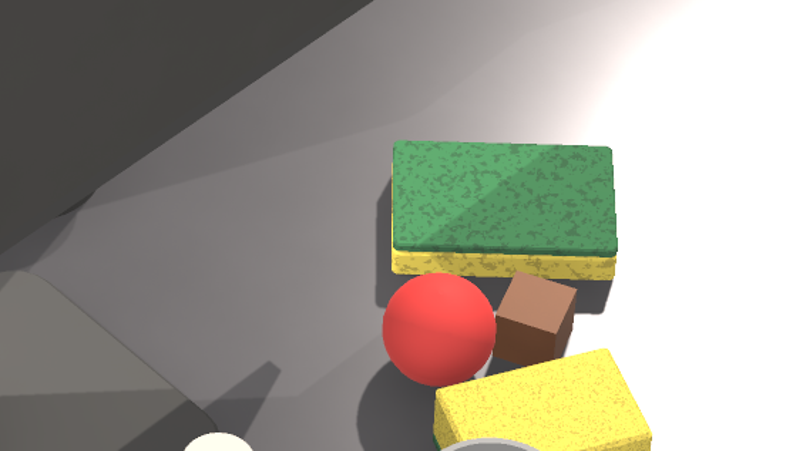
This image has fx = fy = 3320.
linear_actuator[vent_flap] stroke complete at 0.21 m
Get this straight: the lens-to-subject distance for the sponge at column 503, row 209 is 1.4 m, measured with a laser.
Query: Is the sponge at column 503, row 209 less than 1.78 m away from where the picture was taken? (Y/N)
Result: Y
